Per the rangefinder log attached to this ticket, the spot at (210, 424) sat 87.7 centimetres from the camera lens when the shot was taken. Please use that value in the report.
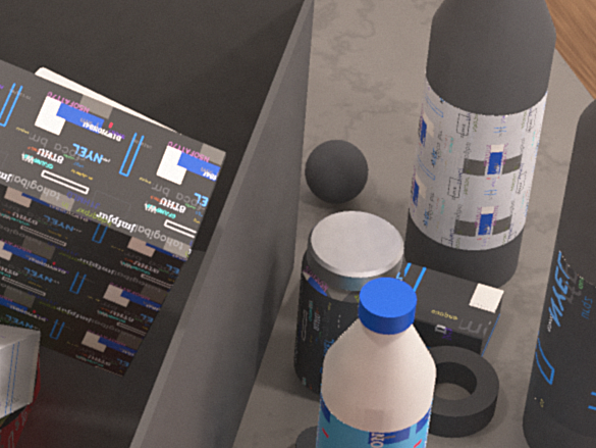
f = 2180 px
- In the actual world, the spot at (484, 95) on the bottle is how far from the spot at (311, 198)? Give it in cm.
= 15.3
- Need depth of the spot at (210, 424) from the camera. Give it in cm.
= 87.7
